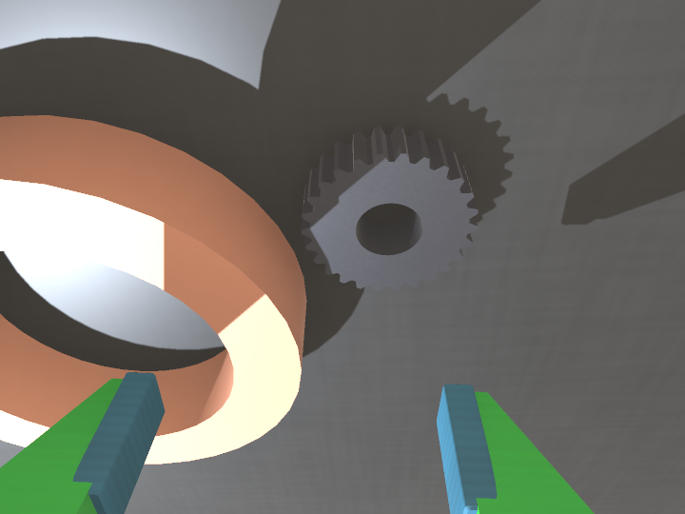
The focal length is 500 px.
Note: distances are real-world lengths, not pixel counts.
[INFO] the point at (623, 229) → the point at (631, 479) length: 155 mm
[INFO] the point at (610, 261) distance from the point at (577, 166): 35 mm
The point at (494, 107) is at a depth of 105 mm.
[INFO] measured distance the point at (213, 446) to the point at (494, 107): 126 mm
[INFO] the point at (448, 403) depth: 101 mm
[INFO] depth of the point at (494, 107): 105 mm
